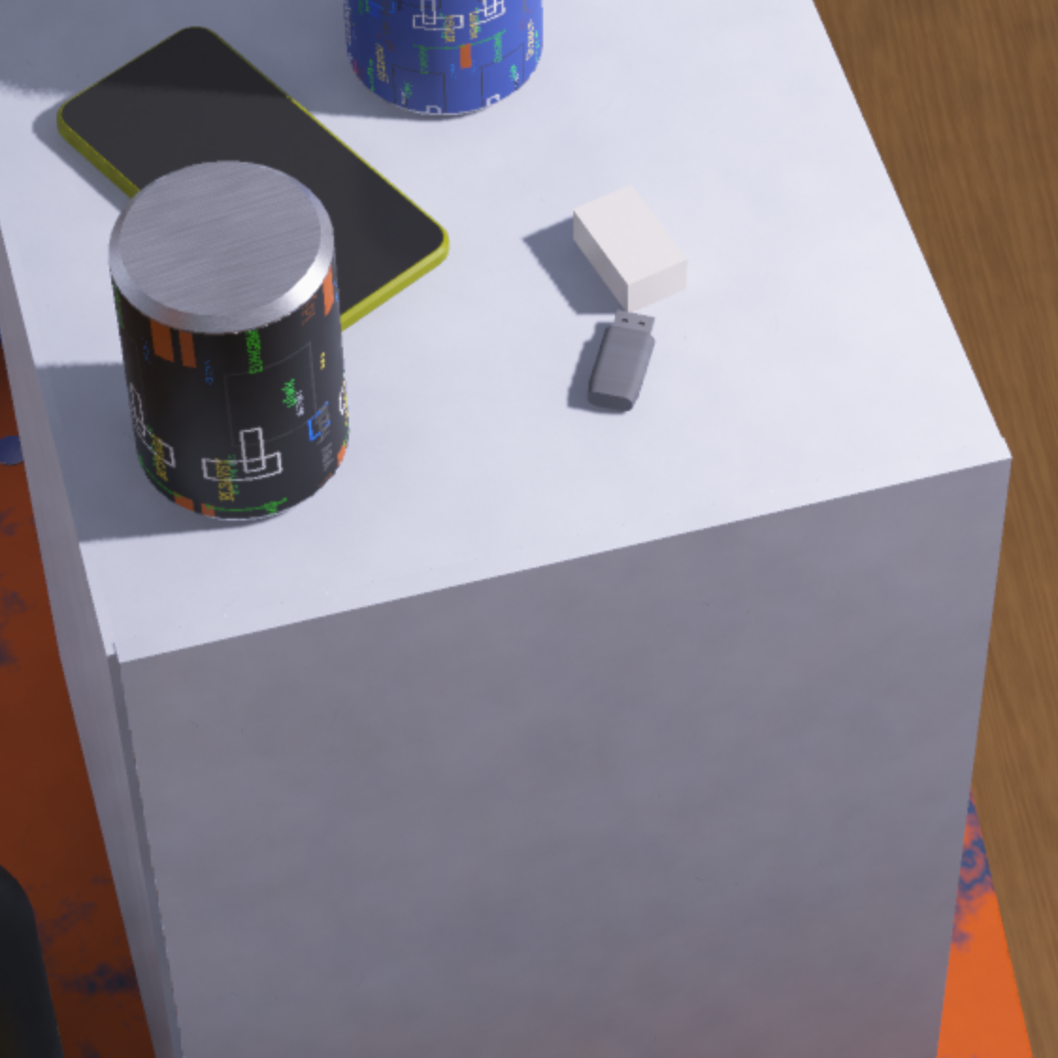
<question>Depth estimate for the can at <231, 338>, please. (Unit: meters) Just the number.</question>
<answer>1.32</answer>
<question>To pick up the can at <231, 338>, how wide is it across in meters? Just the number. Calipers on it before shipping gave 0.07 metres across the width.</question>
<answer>0.07</answer>
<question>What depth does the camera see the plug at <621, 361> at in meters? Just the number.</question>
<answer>1.41</answer>
